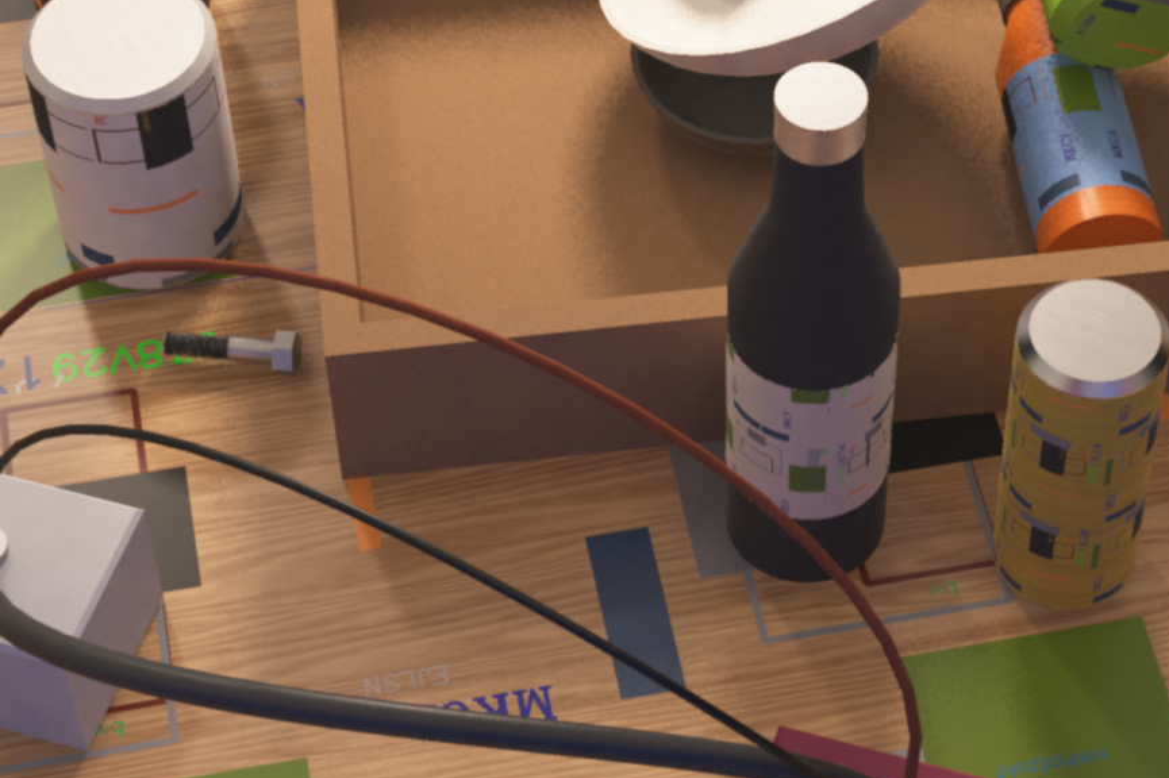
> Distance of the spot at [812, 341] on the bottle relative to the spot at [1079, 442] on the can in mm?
100 mm
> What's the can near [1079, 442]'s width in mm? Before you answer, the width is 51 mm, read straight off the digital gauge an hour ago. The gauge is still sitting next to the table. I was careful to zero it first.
51 mm
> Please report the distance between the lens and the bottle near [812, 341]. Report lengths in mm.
1141 mm
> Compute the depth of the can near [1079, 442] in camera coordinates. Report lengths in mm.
1157 mm
